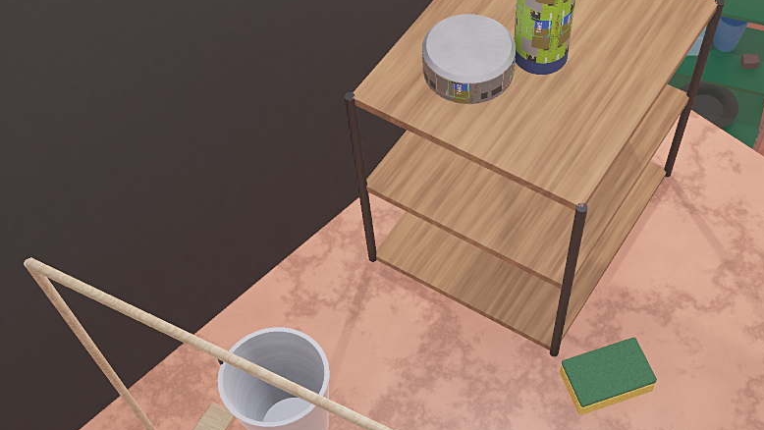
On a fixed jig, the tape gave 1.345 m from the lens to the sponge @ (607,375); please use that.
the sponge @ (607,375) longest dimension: 0.122 m
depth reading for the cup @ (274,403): 0.916 m
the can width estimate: 0.11 m
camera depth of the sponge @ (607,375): 1.345 m
